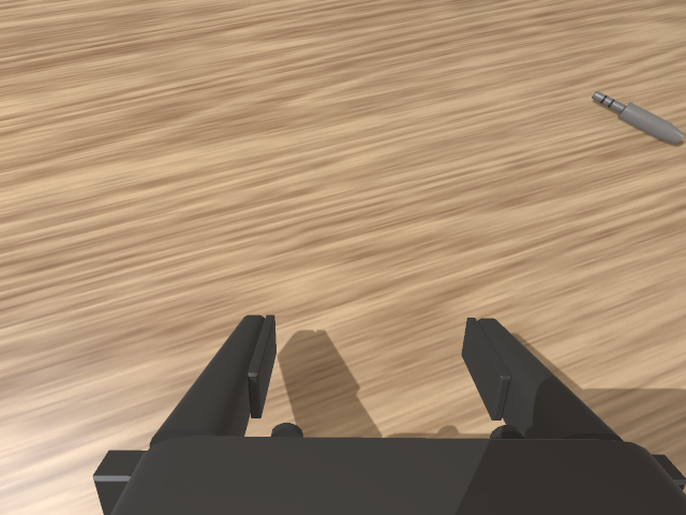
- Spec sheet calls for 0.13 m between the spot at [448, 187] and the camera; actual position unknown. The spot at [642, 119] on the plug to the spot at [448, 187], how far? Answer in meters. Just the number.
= 0.091
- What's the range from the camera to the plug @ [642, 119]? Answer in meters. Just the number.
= 0.171
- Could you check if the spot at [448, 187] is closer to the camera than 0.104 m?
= No.
